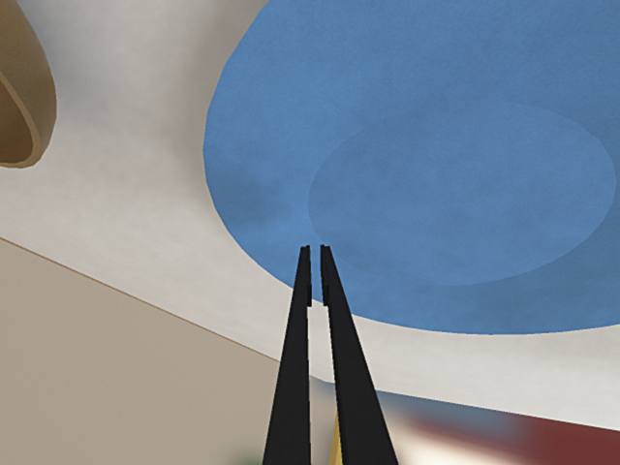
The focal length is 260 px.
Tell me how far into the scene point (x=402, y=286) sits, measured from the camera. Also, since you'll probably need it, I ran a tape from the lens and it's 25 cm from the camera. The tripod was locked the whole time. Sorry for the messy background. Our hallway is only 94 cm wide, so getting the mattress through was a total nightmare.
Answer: 25 cm
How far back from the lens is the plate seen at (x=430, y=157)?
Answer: 13.7 cm
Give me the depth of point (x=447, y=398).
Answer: 68.7 cm
